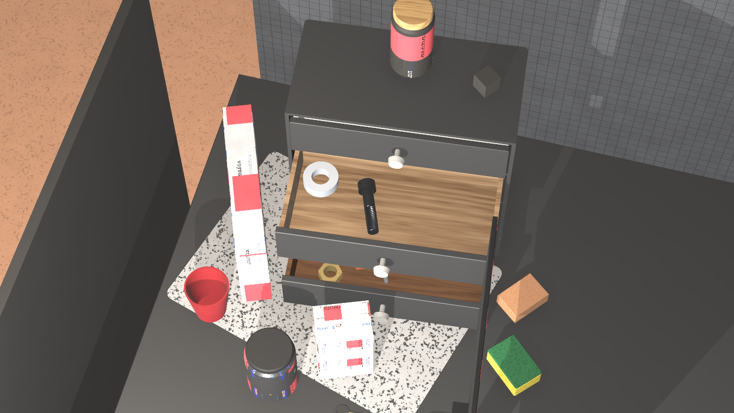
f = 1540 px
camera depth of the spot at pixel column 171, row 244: 3.52 m.
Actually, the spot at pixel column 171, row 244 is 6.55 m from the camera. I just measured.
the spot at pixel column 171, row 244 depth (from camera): 6.55 m.
